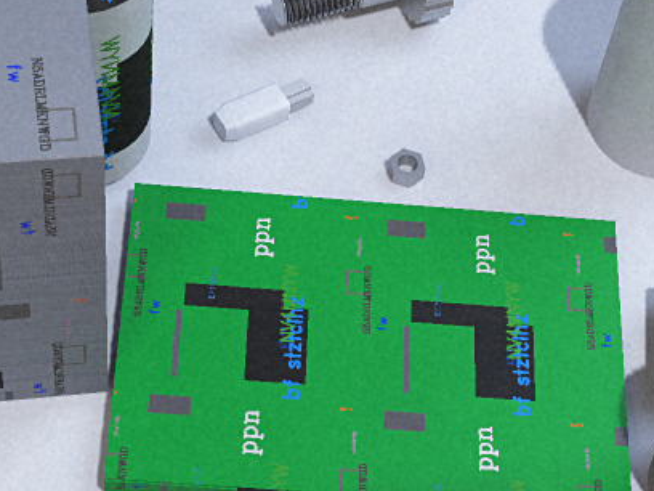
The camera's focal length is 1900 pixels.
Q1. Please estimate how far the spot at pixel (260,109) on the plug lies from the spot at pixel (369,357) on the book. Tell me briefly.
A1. It's about 14.6 centimeters.

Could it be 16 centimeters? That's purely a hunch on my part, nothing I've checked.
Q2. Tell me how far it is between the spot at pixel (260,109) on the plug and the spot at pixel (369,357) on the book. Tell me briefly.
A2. 14.6 centimeters

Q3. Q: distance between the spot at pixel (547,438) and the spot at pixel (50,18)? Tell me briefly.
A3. Around 28.8 centimeters, point to point.

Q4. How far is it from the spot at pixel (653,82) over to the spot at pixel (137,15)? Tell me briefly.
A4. Close to 24.6 centimeters.

